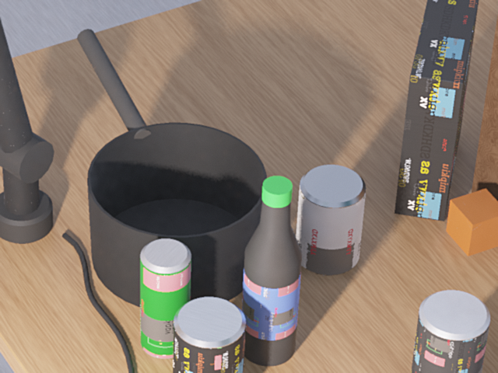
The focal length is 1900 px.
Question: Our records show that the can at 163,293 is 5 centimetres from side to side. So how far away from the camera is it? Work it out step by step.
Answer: True size = 5.0 cm (as stated)
Opposite edges: (141, 298), (189, 298)
Size in pixels = 189 - 141 = 48 px
Depth = focal length × true size / size in pixels = 1900 × 5.0 / 48 = 197.9 cm
